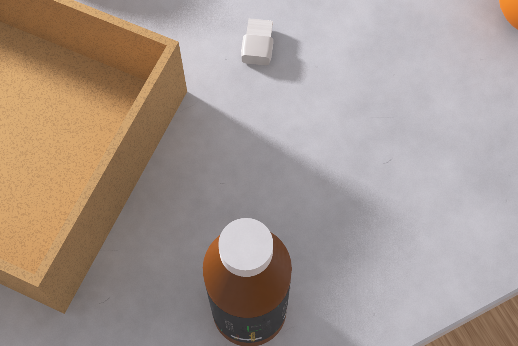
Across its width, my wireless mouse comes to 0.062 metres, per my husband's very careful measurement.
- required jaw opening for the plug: 0.024 metres
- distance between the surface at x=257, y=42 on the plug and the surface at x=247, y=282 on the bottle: 0.26 metres
